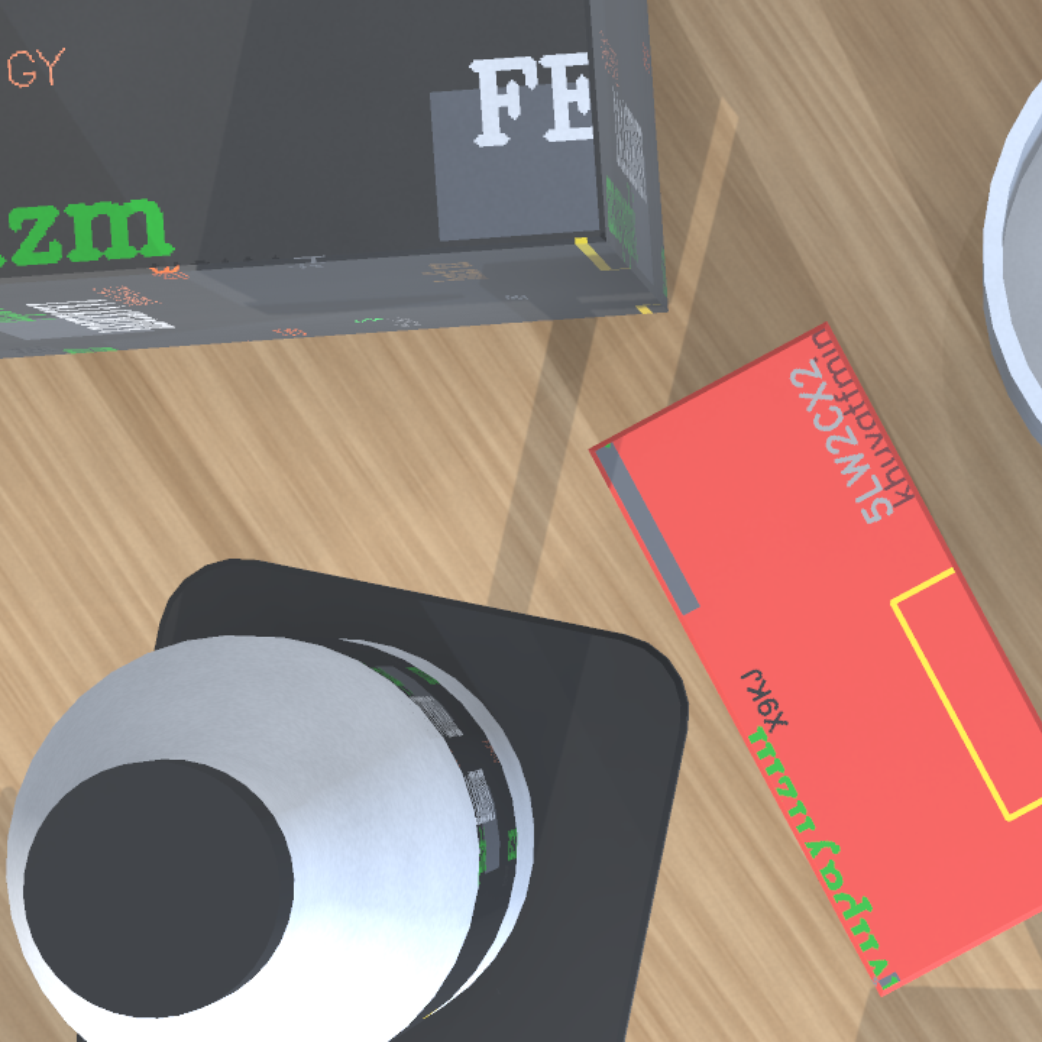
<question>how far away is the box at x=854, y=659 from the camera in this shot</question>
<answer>39 inches.</answer>
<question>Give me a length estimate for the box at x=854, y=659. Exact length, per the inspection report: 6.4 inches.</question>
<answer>6.4 inches.</answer>
